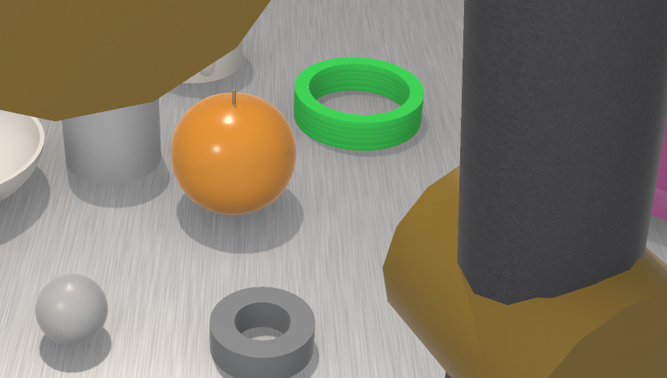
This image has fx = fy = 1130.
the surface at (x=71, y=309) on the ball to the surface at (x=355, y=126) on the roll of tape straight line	27cm
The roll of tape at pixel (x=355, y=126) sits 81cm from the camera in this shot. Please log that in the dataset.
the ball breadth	4cm
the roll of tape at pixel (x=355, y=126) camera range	81cm
